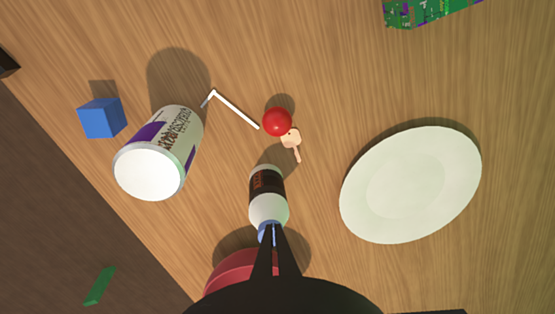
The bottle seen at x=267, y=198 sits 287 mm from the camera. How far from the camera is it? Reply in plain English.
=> 287 mm, going by the figure you gave.
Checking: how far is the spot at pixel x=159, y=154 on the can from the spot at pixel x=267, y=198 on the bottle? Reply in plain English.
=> Straight line: 123 mm.
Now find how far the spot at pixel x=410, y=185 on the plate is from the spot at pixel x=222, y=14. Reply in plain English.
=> It comes to 341 mm.
